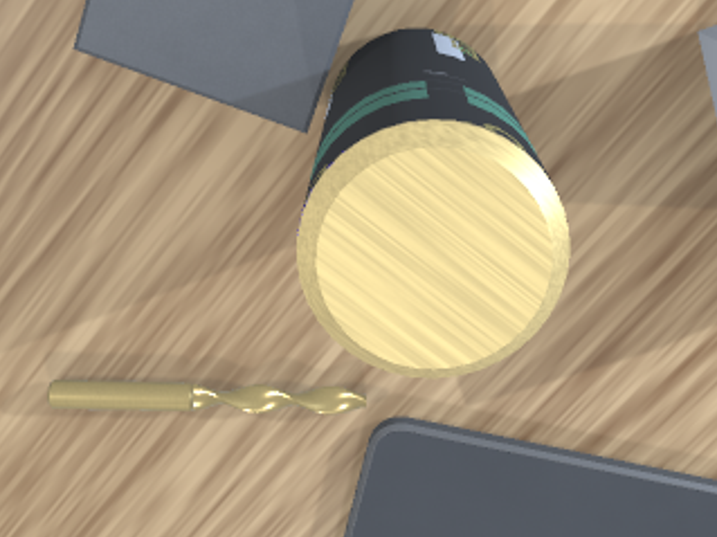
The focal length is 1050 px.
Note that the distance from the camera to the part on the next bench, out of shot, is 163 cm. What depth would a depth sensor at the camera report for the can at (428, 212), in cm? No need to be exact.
20 cm
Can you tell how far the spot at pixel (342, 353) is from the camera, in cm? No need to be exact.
35 cm
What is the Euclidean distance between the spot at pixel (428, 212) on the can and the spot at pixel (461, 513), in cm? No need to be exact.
20 cm
